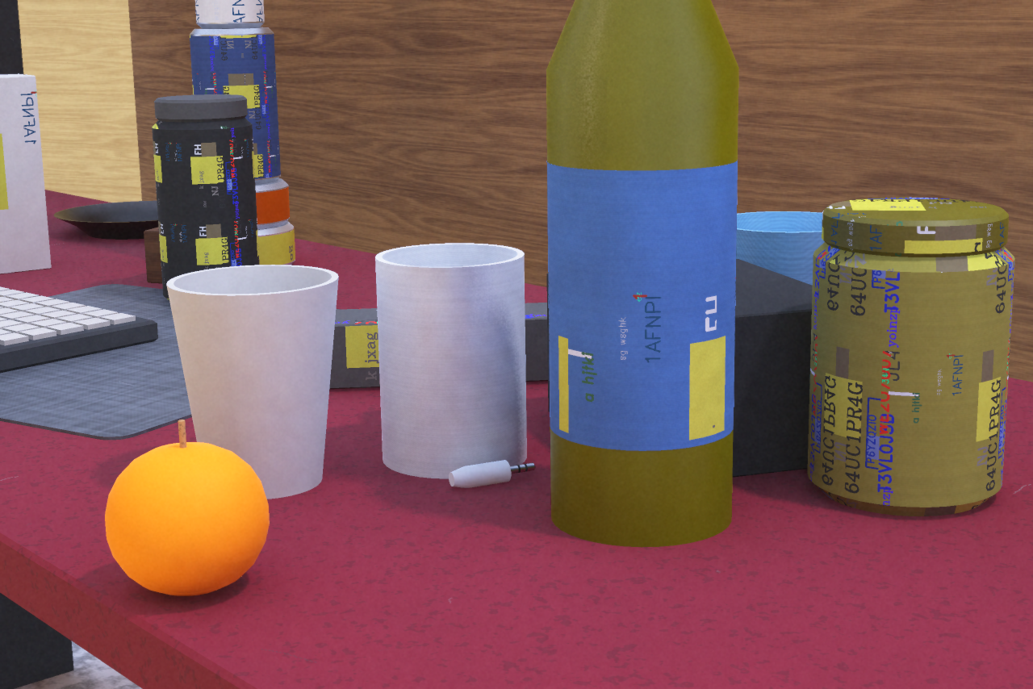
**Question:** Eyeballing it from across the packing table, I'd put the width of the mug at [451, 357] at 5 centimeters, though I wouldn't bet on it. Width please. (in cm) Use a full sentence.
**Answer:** Measured across, the mug at [451, 357] comes to 7 centimeters.

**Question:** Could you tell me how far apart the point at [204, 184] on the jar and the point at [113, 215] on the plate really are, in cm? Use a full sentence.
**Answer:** Taking depth into account, the point at [204, 184] on the jar and the point at [113, 215] on the plate are 47 centimeters apart.

